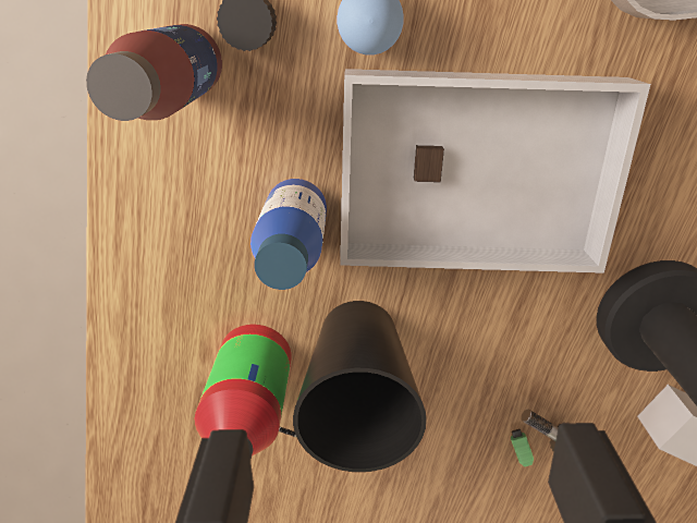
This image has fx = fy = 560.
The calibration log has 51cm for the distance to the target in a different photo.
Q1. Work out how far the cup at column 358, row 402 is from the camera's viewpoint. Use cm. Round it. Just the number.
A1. 43

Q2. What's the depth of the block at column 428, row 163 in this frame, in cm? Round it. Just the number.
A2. 38

